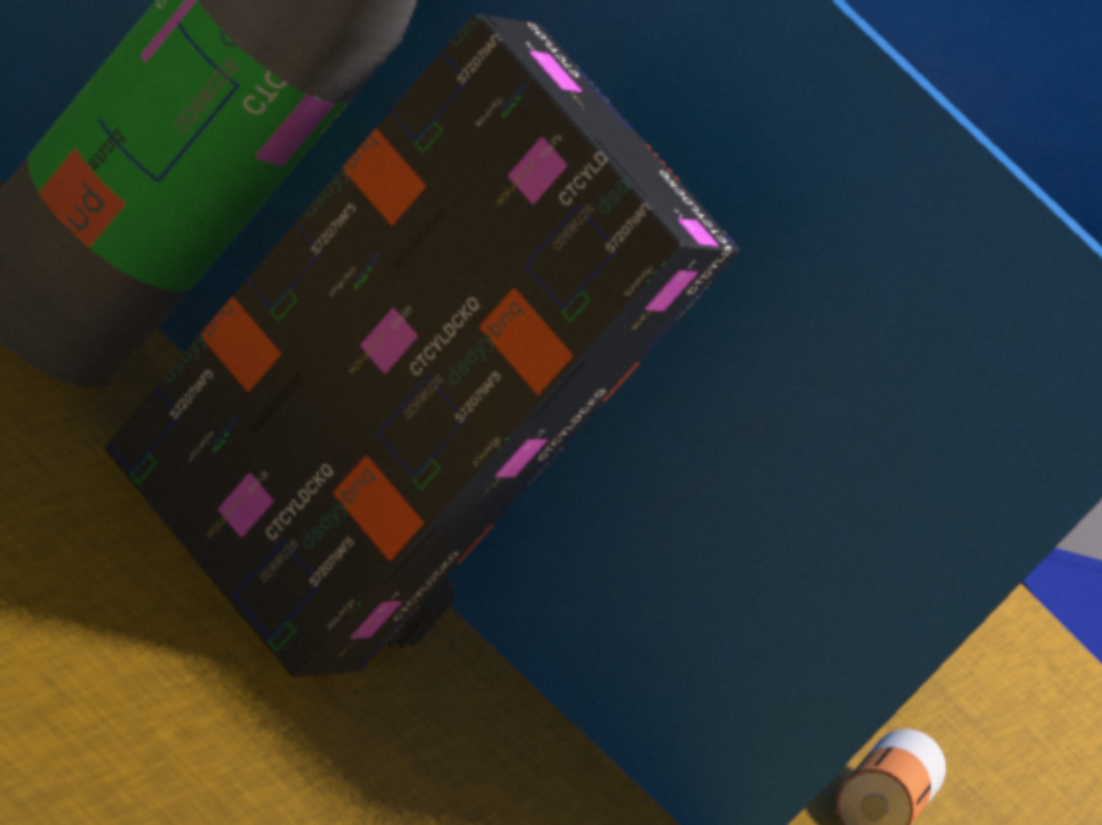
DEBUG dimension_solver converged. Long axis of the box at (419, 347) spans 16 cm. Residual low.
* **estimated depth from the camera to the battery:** 131 cm
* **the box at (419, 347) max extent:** 16 cm
